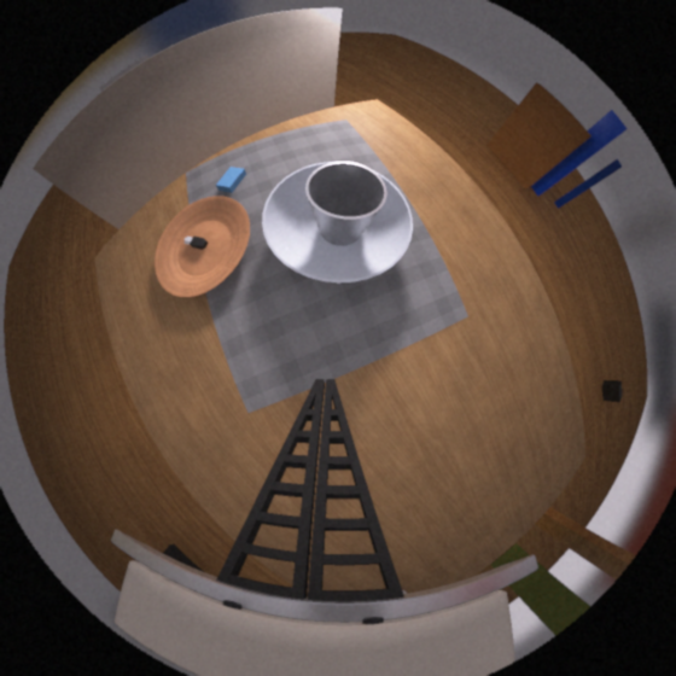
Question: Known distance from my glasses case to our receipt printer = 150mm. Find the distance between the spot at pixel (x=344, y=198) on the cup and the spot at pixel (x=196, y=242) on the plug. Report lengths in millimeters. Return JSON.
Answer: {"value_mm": 222}

